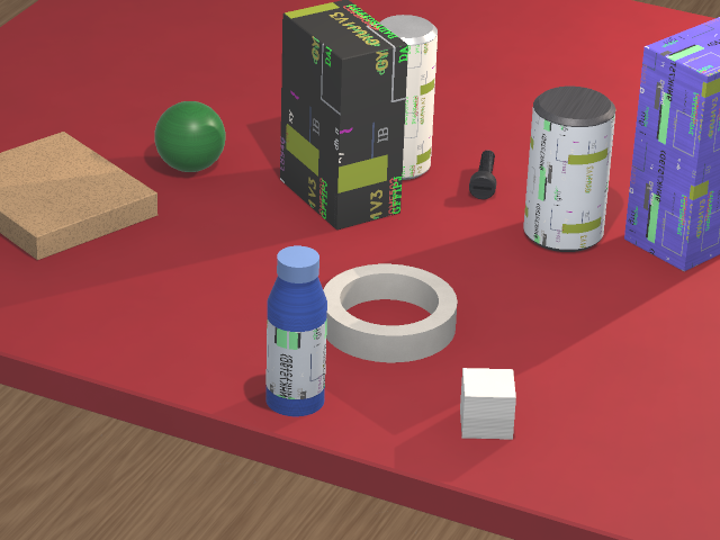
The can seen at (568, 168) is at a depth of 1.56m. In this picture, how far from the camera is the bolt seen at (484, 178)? 1.64m
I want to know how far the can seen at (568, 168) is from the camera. 1.56m
